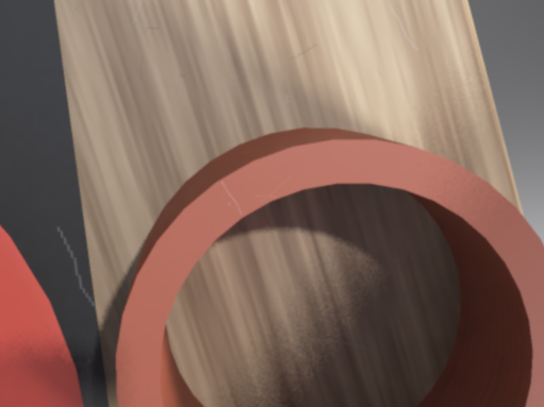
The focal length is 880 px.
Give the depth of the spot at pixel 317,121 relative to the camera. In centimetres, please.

Roughly 21.7 centimetres

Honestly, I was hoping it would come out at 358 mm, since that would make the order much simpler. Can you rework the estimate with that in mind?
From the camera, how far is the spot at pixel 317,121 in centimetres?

Roughly 21.7 centimetres

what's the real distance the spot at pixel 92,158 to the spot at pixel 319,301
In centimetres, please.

Roughly 6.7 centimetres

